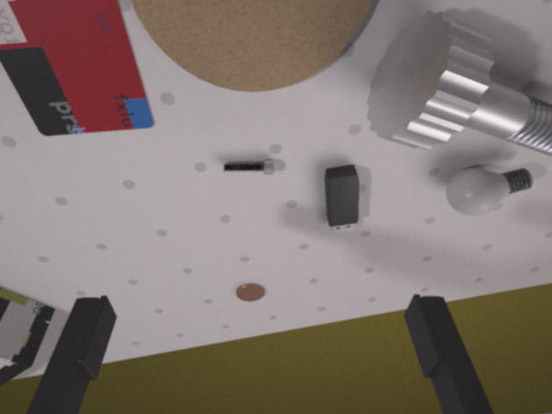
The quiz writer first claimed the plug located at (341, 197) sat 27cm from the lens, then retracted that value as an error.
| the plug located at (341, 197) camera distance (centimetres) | 20 |
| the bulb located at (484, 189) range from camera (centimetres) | 19 |
